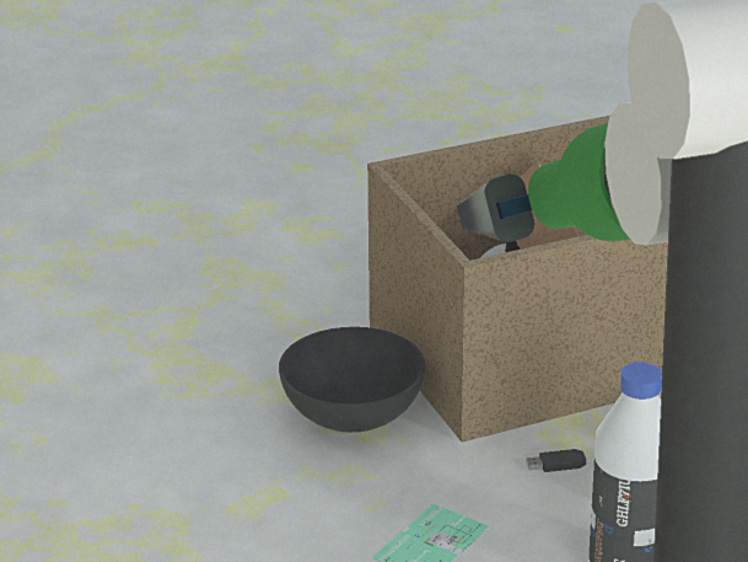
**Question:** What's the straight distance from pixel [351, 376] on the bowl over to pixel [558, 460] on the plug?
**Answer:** 0.21 m

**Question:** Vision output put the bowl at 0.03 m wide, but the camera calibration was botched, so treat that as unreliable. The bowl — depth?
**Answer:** 1.83 m

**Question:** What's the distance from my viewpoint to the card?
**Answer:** 1.65 m

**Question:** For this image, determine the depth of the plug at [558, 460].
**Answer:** 1.73 m

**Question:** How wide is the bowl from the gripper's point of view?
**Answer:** 0.12 m

